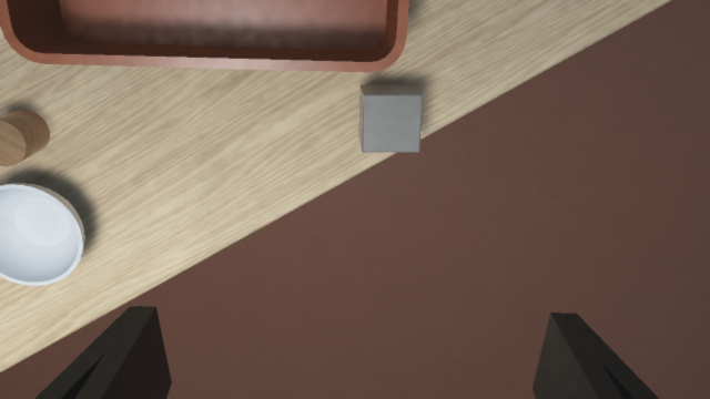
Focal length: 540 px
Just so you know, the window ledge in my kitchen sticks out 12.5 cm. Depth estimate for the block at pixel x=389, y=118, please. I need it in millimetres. Its depth is about 377mm.
